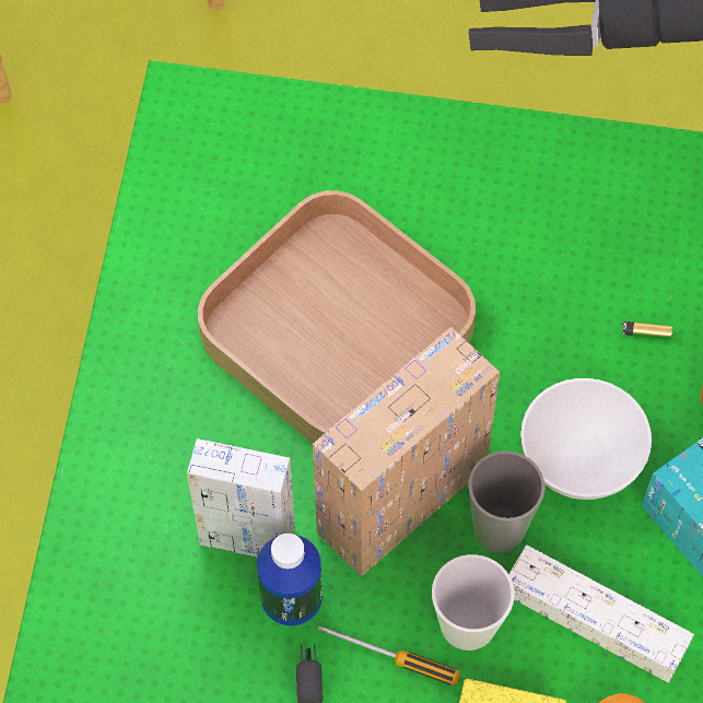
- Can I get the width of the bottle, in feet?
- Approximately 0.2 ft
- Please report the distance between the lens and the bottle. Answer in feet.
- Approximately 6.1 ft
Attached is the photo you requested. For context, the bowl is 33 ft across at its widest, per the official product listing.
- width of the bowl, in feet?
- About 0.4 ft, going by the photo. Is 33 ft a typo?
